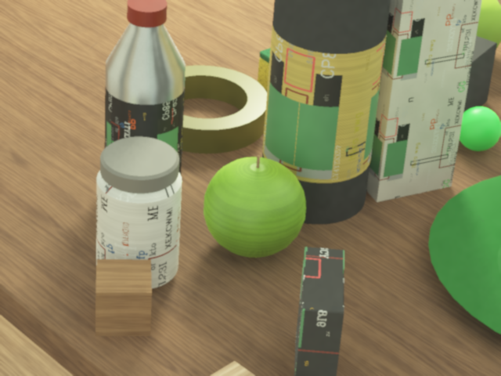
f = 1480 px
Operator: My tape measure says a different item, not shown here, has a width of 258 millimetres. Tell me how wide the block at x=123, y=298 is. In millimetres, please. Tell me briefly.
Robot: I'd say 39 millimetres.
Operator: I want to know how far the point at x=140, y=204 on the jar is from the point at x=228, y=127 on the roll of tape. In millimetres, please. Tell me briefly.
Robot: It's about 225 millimetres.
